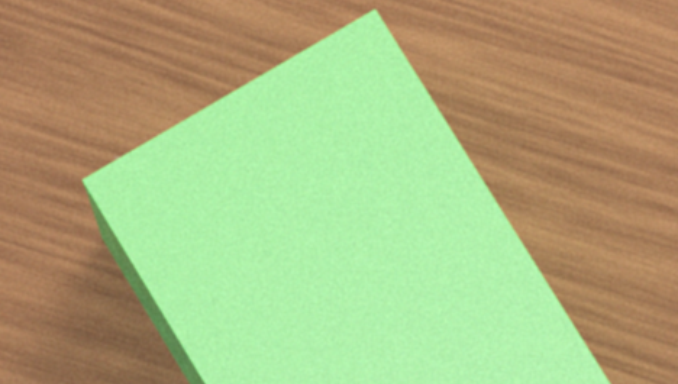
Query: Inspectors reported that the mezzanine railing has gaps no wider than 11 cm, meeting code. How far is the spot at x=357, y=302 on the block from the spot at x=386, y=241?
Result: 1 cm
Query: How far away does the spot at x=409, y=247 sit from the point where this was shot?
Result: 64.8 cm
